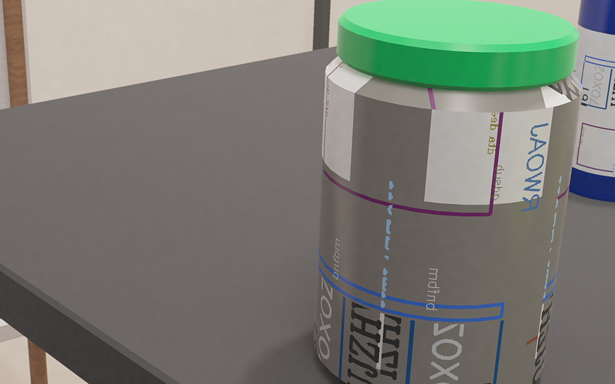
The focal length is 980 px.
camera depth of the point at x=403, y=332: 33.3 centimeters
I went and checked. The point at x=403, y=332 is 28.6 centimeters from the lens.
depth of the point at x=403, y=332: 28.6 centimeters
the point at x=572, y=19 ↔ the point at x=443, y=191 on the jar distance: 350.1 centimeters
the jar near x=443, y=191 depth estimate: 26.8 centimeters
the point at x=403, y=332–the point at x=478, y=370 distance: 2.6 centimeters
